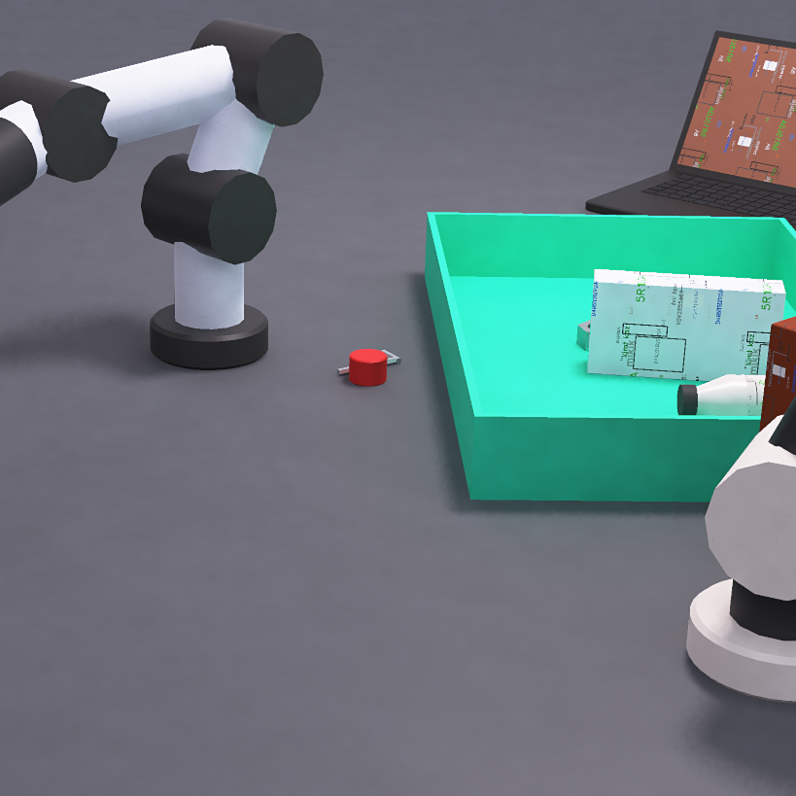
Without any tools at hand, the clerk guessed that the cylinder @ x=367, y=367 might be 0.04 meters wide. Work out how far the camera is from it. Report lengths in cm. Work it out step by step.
Physical span: about 3.5 cm
Opposite edges: (349, 367), (386, 367)
Apparent span = 386 - 349 = 37 px
Focal length: about 1910 px
Distance = focal length * physical span / apparent span = 1910 * 3.5 / 37 = 180.7 cm
